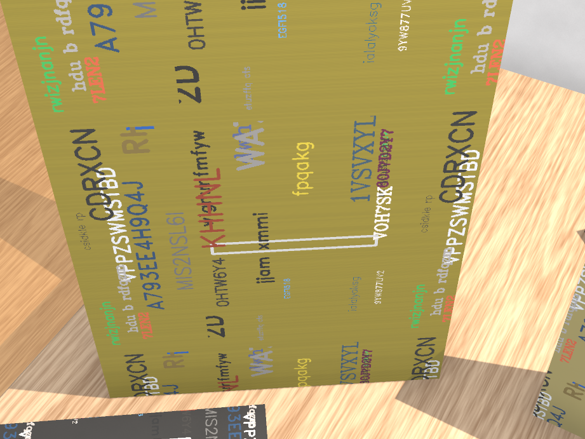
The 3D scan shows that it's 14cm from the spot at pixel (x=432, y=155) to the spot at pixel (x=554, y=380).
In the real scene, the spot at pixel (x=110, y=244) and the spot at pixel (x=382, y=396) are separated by 16.5cm, point to point.
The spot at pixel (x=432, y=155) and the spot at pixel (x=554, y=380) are 14cm apart.
